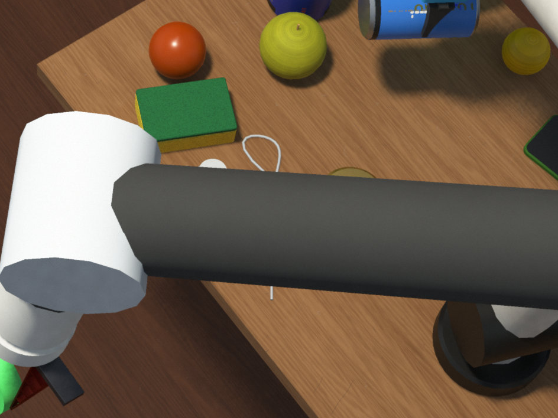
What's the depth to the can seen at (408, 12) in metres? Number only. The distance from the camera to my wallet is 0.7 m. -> 1.58
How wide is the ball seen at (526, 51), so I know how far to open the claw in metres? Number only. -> 0.06
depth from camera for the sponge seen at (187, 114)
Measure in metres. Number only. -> 1.66
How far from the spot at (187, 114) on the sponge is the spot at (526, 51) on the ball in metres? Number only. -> 0.41
